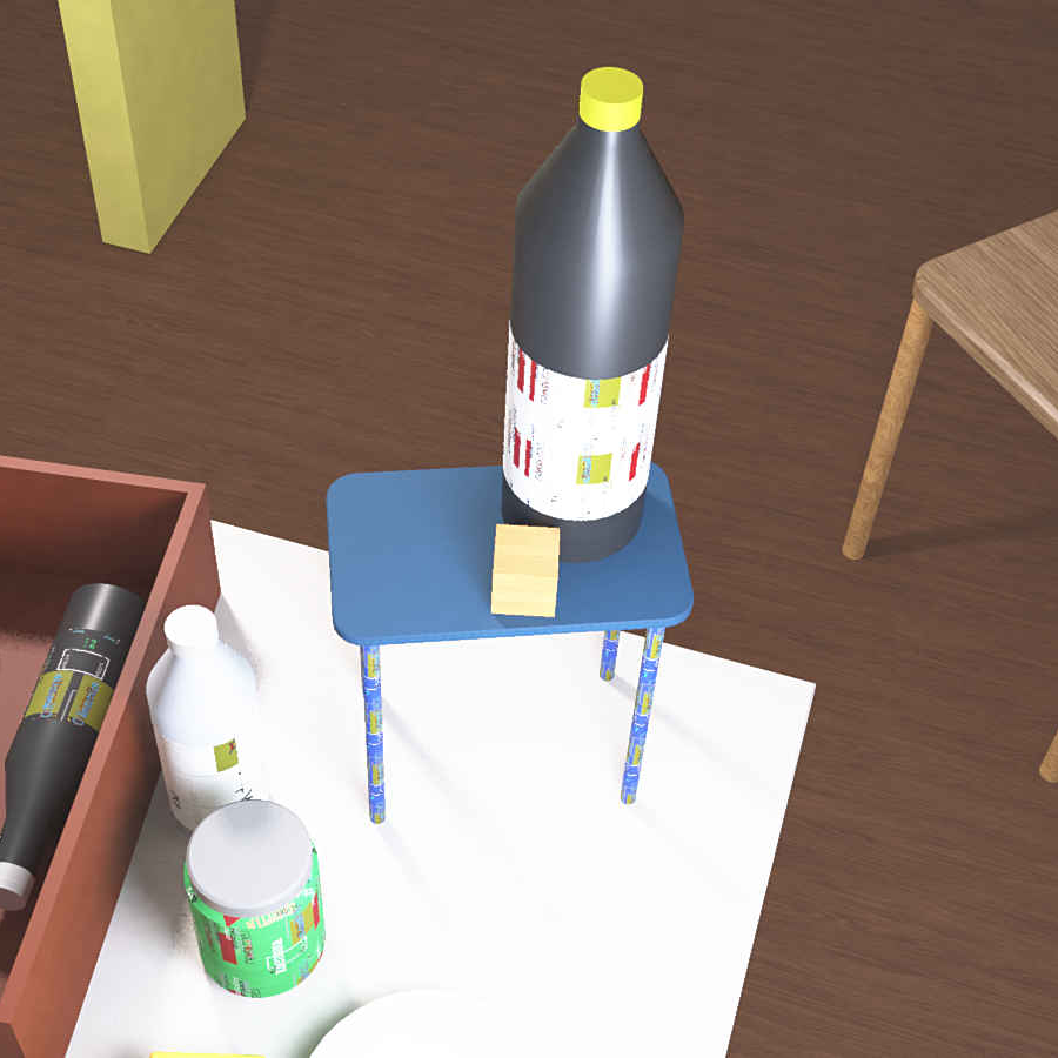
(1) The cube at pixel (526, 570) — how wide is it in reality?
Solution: It's about 1.4 inches across.
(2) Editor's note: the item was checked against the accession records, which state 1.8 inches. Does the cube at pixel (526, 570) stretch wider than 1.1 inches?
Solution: yes
